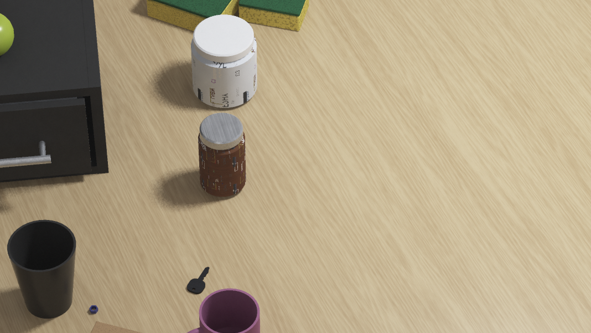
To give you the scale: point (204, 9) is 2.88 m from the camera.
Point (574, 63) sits 2.87 m from the camera.
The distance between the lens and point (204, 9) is 2.88 m.
